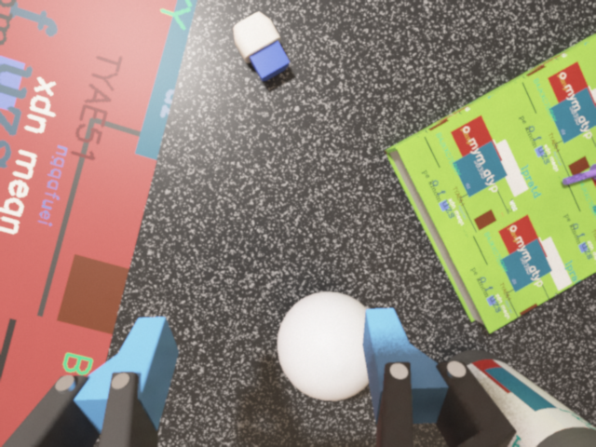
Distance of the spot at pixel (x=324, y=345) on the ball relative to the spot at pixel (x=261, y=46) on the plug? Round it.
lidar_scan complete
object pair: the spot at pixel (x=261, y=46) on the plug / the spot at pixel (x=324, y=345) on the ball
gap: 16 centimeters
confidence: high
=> 16 centimeters.
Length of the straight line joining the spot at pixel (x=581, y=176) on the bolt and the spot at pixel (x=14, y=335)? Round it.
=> 34 centimeters.
